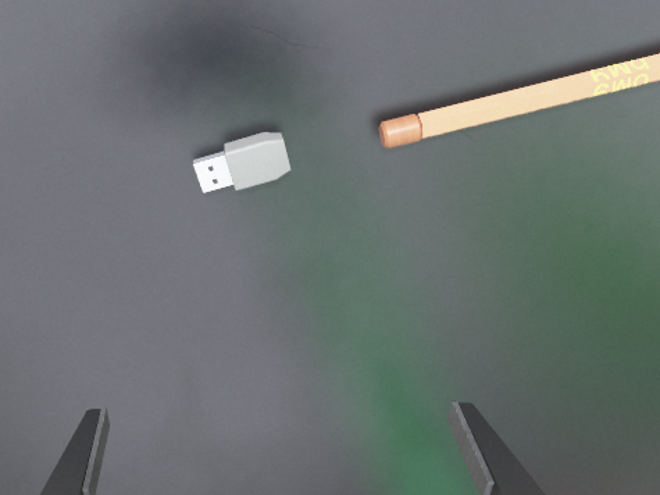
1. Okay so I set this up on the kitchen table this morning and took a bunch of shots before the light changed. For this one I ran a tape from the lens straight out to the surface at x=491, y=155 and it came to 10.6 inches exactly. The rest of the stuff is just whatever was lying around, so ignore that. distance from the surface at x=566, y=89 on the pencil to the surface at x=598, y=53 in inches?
0.8
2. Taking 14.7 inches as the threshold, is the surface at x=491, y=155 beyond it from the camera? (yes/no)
No
